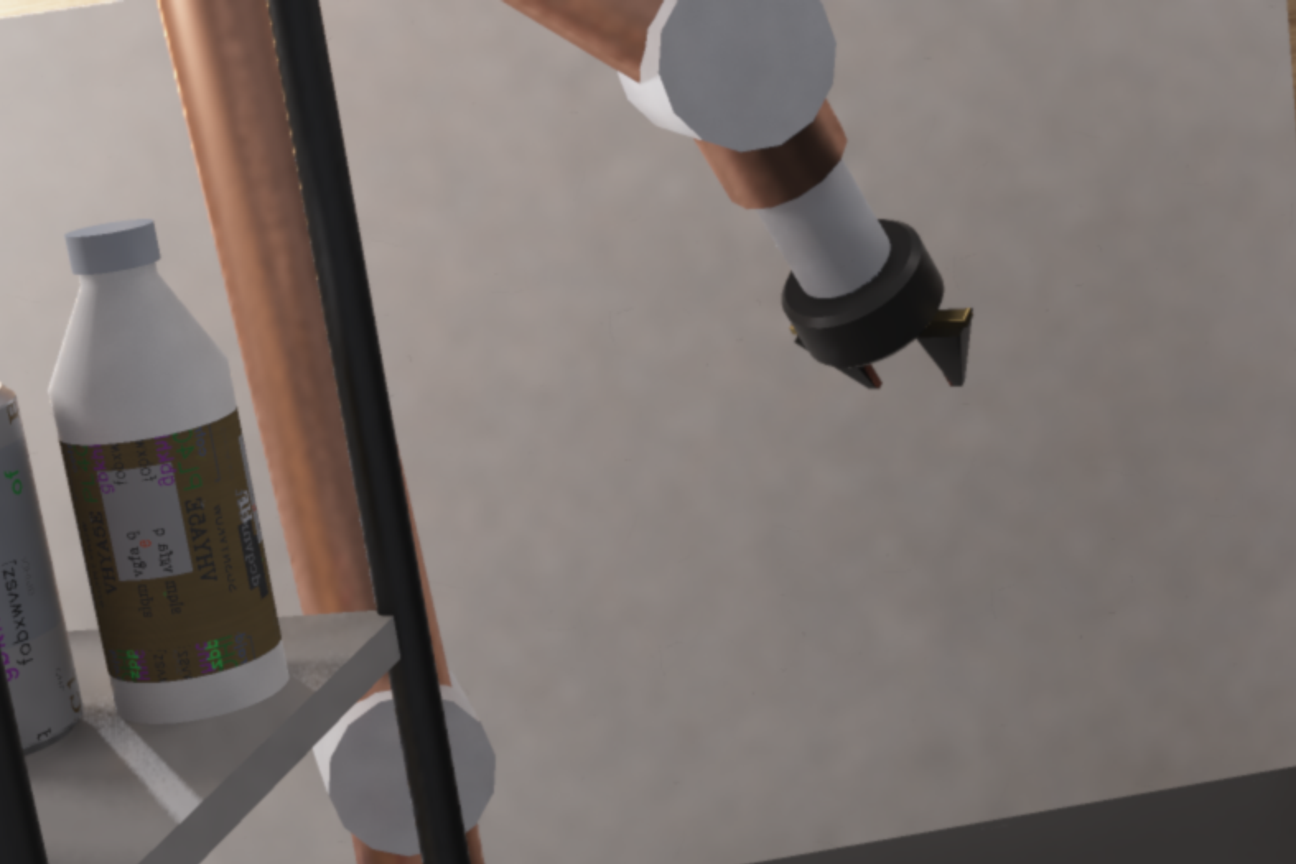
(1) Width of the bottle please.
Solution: 60 mm
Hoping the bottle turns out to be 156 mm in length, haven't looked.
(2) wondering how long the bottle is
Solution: 171 mm
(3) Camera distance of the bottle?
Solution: 848 mm
